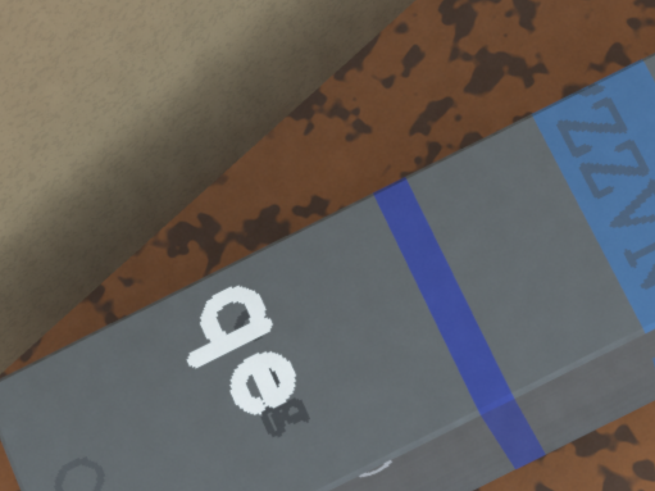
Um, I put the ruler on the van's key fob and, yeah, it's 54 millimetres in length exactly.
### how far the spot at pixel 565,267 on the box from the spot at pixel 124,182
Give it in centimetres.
~8.4 cm

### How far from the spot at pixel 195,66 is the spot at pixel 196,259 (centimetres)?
~4.7 cm

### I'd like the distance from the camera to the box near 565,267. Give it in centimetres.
~34.8 cm

